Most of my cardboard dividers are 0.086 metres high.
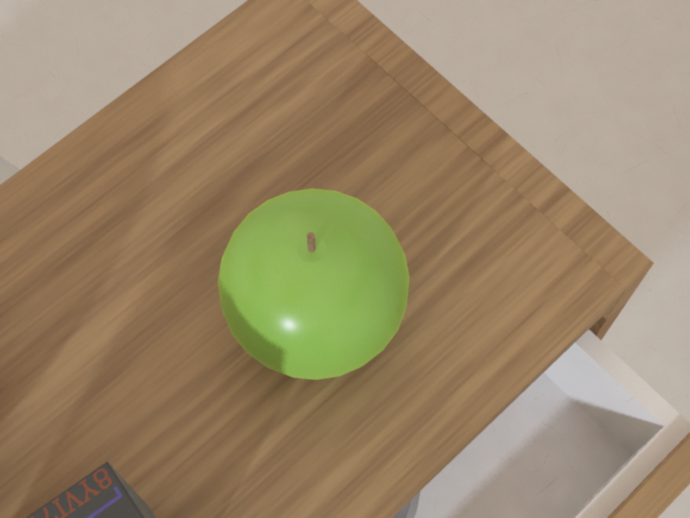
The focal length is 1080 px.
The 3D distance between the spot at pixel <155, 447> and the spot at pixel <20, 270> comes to 0.087 metres.
